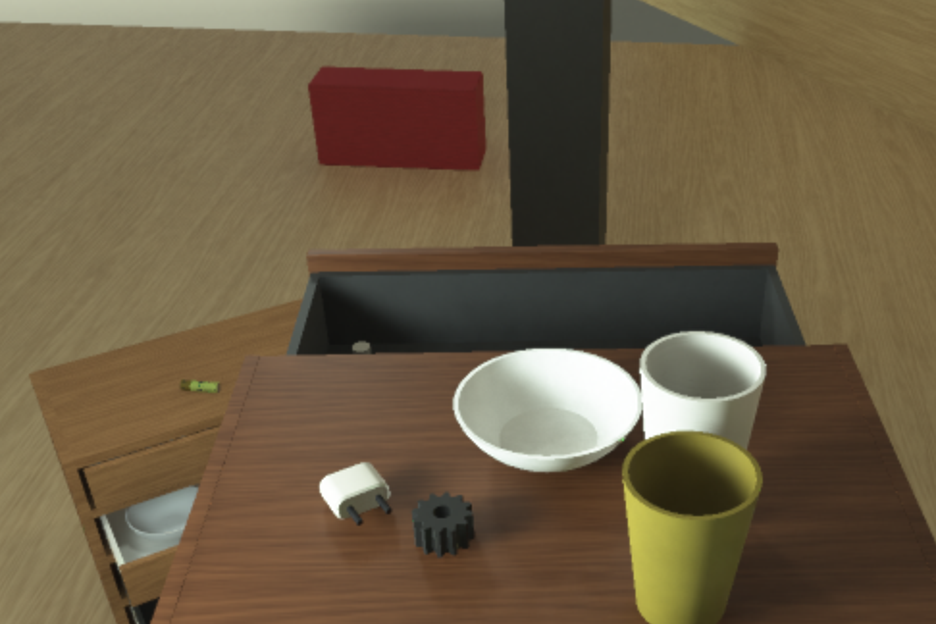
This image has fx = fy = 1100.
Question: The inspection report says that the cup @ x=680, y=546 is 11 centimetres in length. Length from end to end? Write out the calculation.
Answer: True size = 11.0 cm (from the question)
So the length is 11.0 cm.
